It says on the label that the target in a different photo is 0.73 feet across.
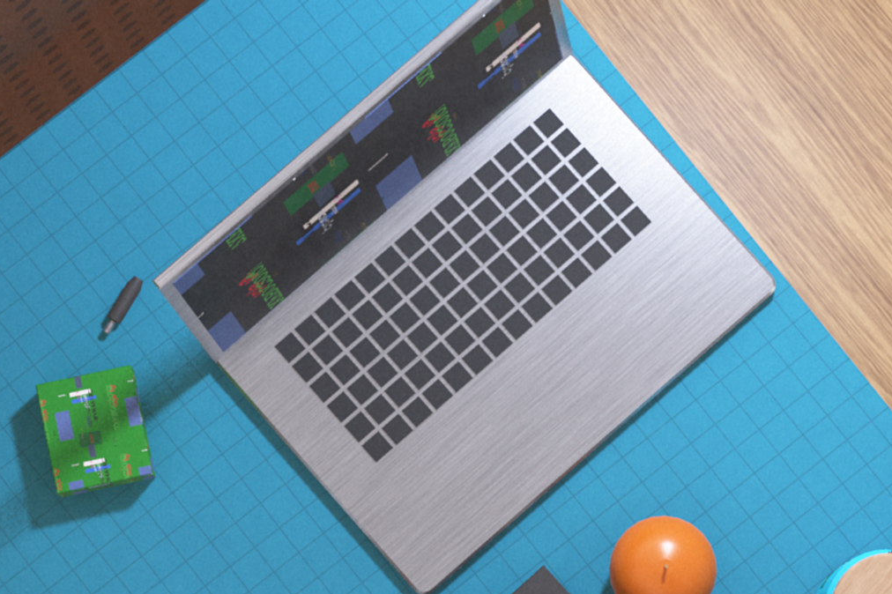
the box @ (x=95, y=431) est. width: 0.2 feet
